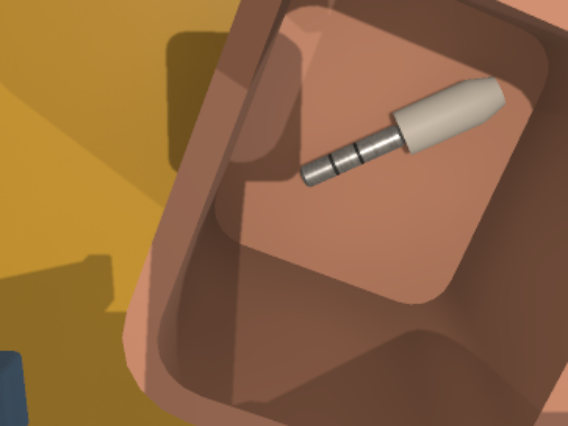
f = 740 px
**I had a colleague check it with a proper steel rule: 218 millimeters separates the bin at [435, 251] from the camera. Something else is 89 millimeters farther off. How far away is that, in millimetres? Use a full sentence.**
That would be 307 millimeters.

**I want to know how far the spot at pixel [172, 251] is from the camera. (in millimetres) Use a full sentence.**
Relative to the camera, the spot at pixel [172, 251] sits at a depth of 135 millimeters.

